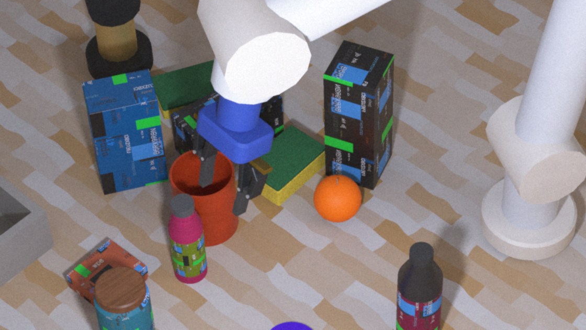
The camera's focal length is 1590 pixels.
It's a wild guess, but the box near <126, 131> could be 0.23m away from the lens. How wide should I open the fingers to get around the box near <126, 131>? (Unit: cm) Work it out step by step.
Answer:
Depth ≈ 214.7 cm
Edges: (92, 138), (160, 125)
Apparent size = sqrt((160 - 92)^2 + (138 - 125)^2) = 69 px
Physical size = depth * apparent size / focal length = 214.7 * 69 / 1590 = 9.3 cm
